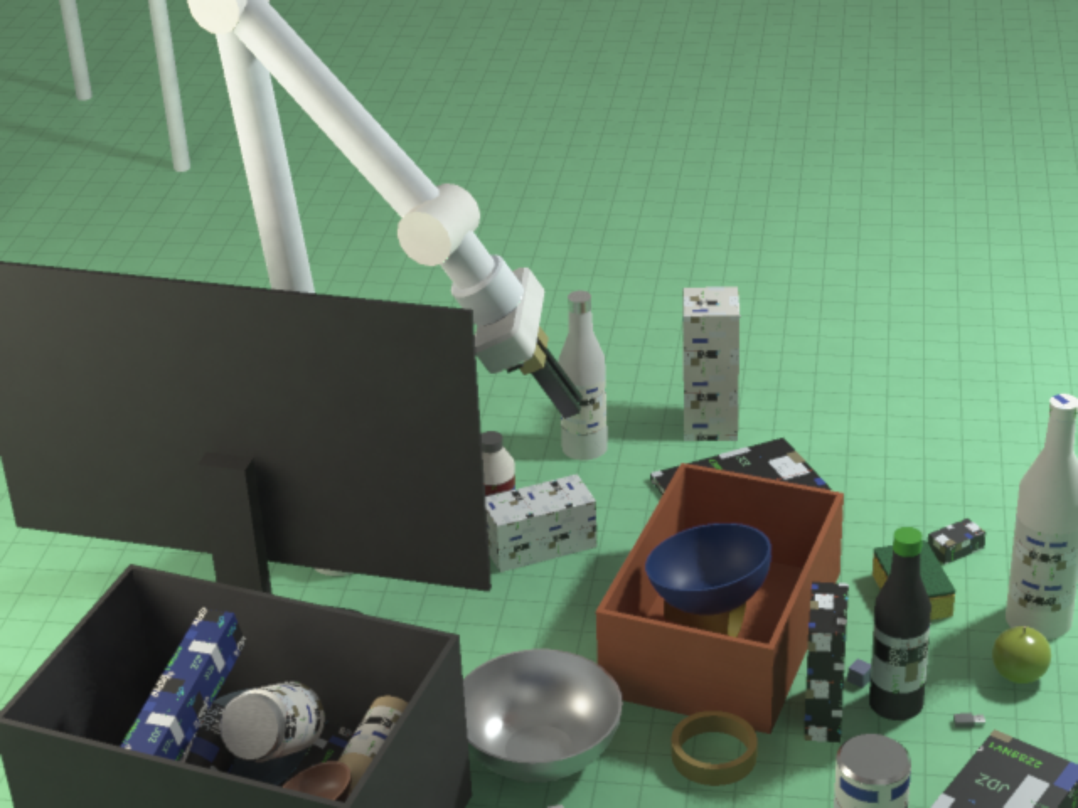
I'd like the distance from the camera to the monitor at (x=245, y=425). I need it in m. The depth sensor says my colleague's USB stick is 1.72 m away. ~2.2 metres
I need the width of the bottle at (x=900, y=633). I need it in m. ~0.06 metres
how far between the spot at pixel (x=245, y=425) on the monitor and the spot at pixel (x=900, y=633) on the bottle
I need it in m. ~0.74 metres
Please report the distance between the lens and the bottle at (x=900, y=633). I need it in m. ~2.18 metres
